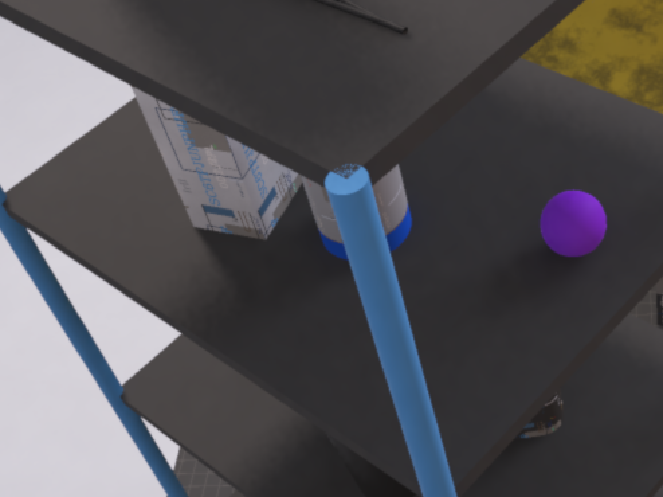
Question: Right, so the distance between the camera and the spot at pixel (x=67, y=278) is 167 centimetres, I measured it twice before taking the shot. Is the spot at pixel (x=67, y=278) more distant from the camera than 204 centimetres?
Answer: no

